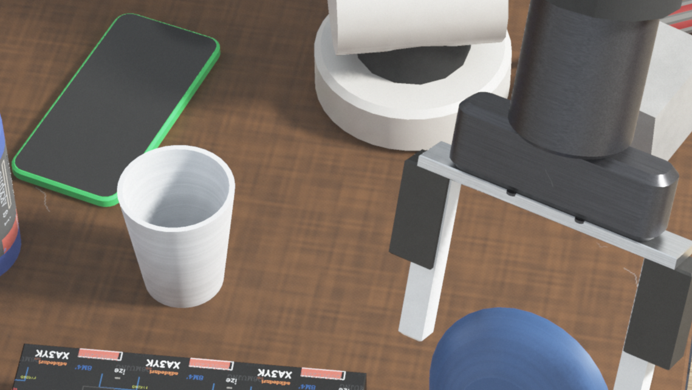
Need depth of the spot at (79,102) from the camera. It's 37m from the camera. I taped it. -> That 37m doesn't fit this picture. I'd estimate 1.533m.
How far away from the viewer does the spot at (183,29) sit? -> 1.576m
